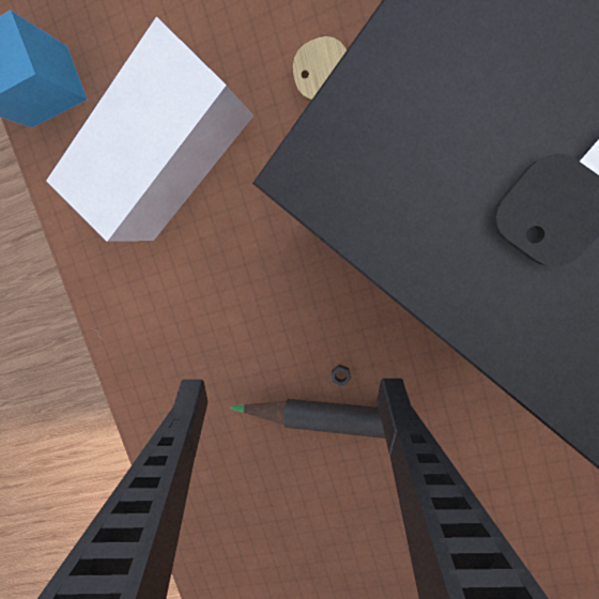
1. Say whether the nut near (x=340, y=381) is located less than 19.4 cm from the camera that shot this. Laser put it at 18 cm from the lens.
yes
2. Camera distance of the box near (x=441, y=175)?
around 8 cm
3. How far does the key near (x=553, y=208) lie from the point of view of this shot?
around 7.5 cm
